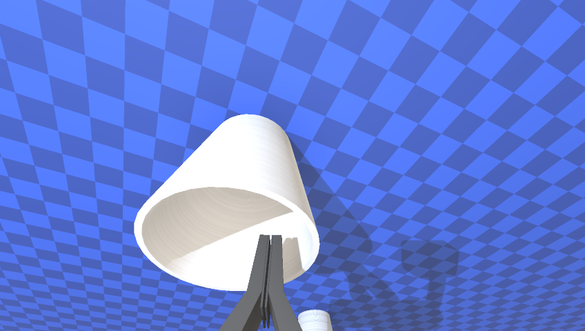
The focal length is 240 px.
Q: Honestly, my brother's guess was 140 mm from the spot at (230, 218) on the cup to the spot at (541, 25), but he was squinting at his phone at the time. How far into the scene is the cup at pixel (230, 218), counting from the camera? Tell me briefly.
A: Looks like 161 mm.
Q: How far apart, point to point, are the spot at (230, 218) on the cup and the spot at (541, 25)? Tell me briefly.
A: Around 212 mm, point to point.
